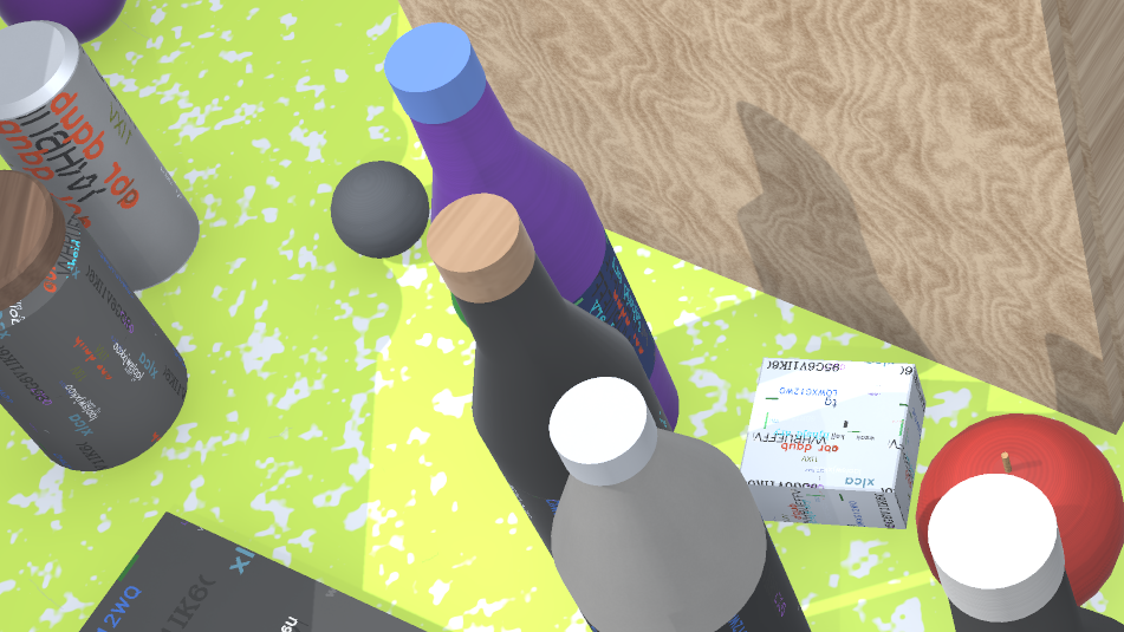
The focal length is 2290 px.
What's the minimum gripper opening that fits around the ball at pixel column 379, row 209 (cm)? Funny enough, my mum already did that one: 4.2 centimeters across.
4.2 centimeters
